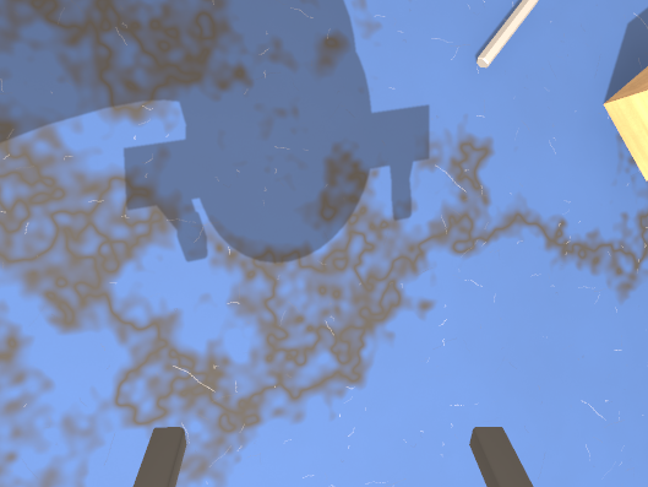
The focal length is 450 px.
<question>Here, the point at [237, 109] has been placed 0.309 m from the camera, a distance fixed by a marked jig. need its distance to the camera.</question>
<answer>0.309 m</answer>
